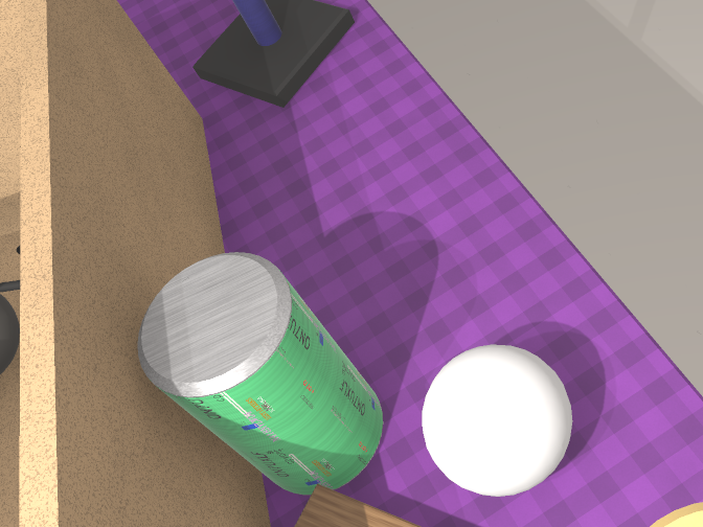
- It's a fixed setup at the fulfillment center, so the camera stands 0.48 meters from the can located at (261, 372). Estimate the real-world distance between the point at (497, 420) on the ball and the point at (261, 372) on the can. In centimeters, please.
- Straight line: 13.3 cm.
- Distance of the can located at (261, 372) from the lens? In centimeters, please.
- According to the information above, 48 cm.
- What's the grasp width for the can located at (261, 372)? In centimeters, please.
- 8.8 cm
